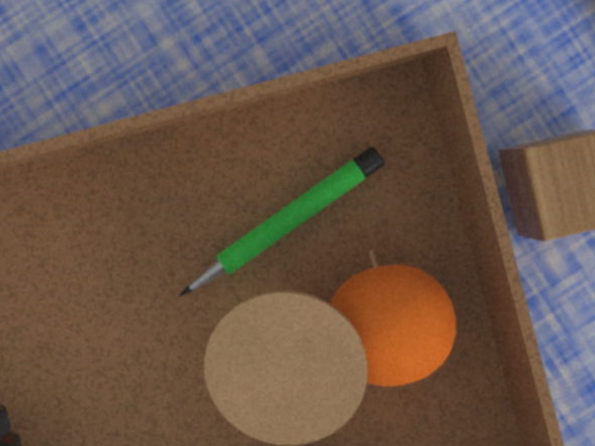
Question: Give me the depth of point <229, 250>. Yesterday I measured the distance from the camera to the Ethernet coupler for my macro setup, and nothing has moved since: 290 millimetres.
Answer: around 666 millimetres

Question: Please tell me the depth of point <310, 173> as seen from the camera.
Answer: around 680 millimetres

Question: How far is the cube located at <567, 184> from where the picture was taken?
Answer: around 642 millimetres

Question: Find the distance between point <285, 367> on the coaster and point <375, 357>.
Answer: around 49 millimetres

